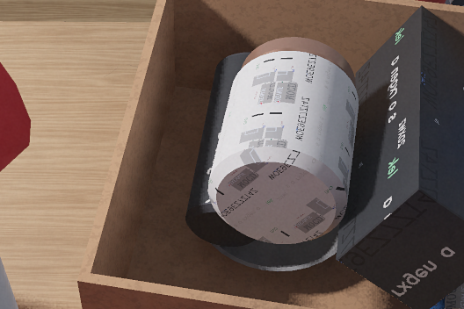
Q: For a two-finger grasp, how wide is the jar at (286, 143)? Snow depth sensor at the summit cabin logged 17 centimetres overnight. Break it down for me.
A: Distance ≈ 62.1 cm
Edges: (220, 132), (353, 148)
Size in the image = √((353 - 220)² + (148 - 132)²) = 134 px
Focal length ≈ 1040 px
Physical size = distance × size in the image / focal length = 62.1 × 134 / 1040 = 8.0 cm
